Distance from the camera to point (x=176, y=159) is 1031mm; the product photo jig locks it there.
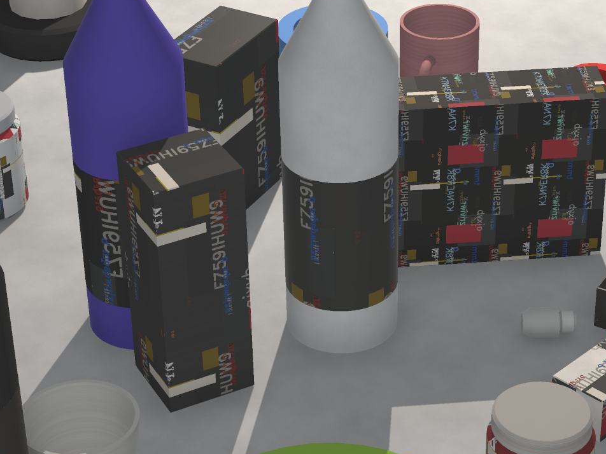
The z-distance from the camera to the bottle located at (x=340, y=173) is 1059mm.
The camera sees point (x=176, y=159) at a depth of 1031mm.
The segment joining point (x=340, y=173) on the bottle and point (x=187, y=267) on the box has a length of 103mm.
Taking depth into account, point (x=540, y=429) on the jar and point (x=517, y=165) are 279mm apart.
